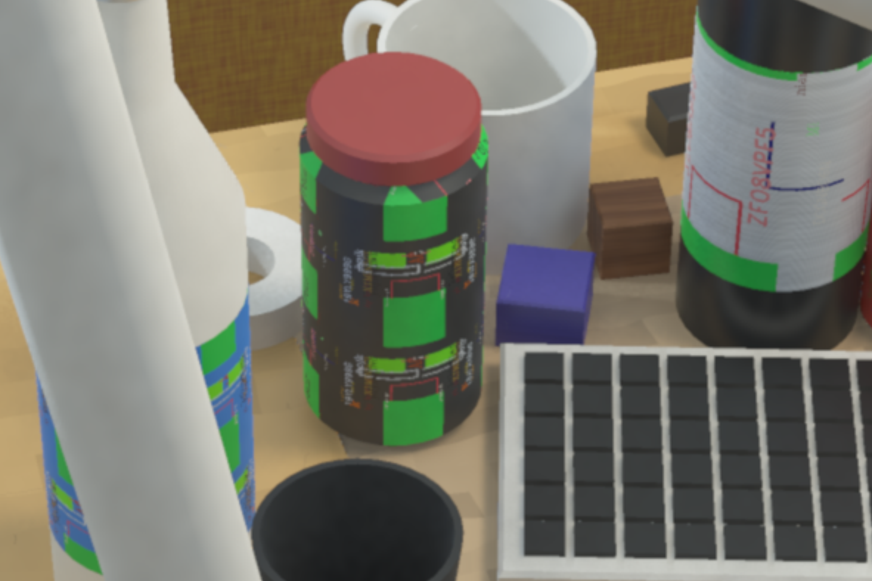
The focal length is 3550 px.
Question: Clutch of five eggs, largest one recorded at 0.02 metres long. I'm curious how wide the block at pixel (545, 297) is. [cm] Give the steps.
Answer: Depth: about 142.9 cm
Opposite edges: (497, 294), (591, 304)
Size in the image = sqrt((591 - 497)^2 + (304 - 294)^2) = 95 px
True size = depth * size in the image / focal length = 142.9 * 95 / 3550 = 3.8 cm
